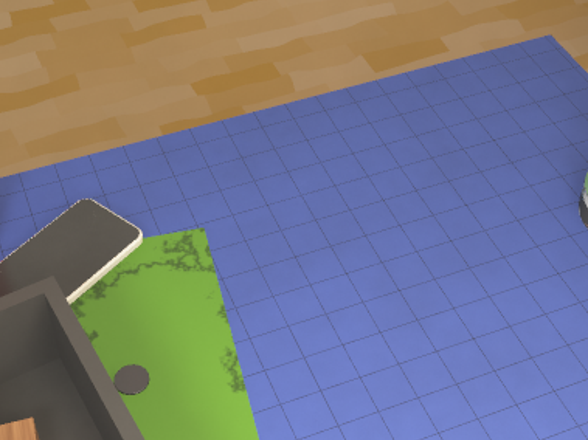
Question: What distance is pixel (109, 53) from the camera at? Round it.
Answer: 2.27 meters

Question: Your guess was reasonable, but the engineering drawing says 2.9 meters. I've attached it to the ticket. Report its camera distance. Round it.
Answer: 2.9 meters

